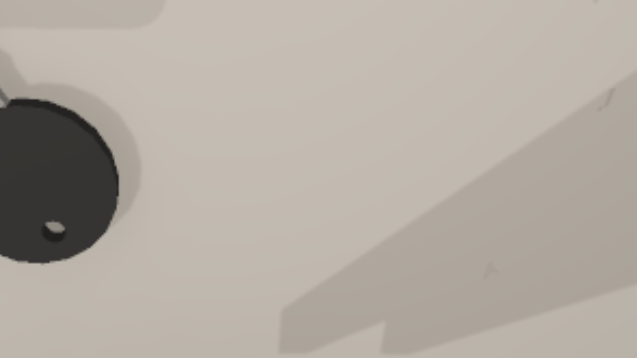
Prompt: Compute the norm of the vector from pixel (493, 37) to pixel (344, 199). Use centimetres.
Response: About 3.2 cm

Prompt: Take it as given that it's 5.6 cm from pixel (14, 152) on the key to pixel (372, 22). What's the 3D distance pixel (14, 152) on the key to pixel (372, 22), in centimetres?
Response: 5.6 cm

